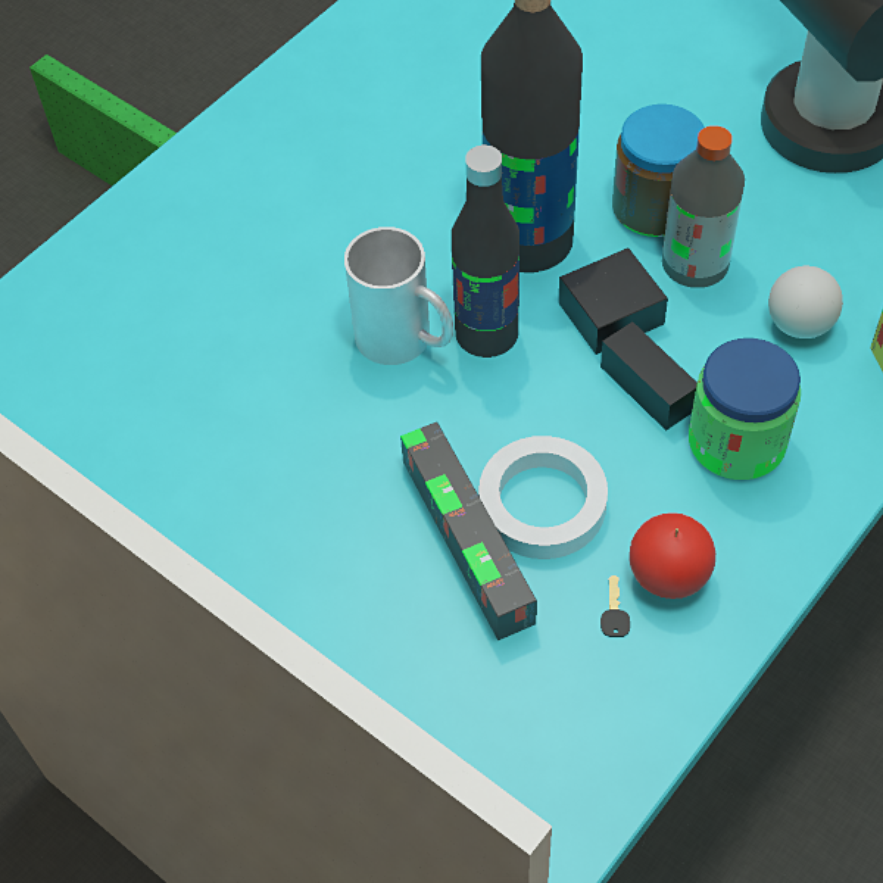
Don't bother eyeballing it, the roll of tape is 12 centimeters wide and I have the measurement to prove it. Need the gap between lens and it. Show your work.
Real span ≈ 12.0 cm (from the question)
Endpoints: (494, 524), (600, 465)
Apparent span = √((600 − 494)² + (524 − 465)²) = 121 px
Focal length ≈ 1520 px
Depth = focal length × real span ÷ apparent span = 1520 × 12.0 ÷ 121 = 150.7 cm
